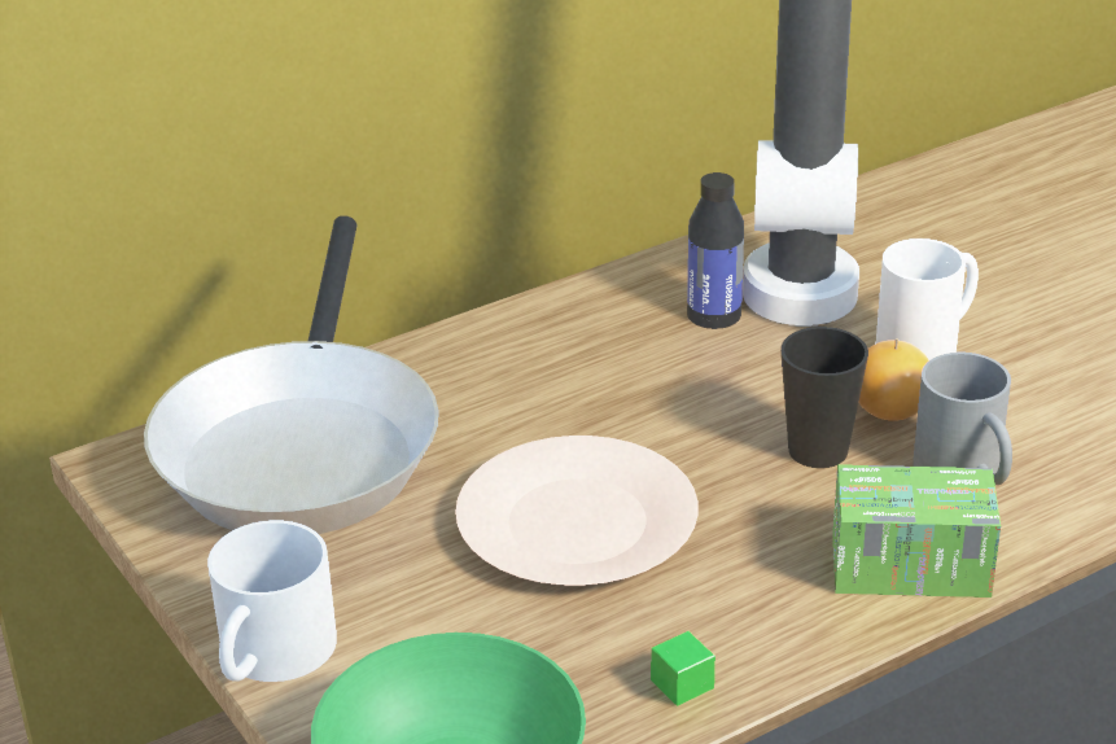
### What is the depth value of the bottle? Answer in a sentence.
In camera coordinates, the bottle has a depth of 1.88 metres.

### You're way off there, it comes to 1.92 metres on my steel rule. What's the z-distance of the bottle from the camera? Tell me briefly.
The camera depth at the bottle is 1.92 metres.

